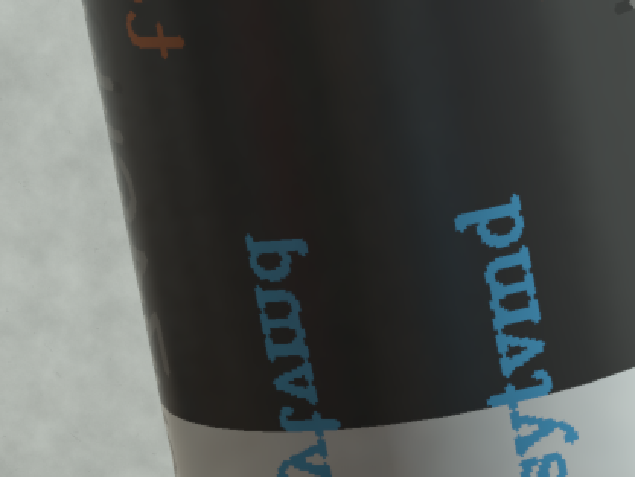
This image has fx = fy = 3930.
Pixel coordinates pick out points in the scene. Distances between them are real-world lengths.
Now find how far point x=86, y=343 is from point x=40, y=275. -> About 7.4 cm, straight-line.
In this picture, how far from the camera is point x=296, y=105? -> I'd say 39 cm.
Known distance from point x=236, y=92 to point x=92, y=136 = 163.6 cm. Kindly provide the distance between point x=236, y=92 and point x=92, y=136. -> It comes to 163.6 cm.
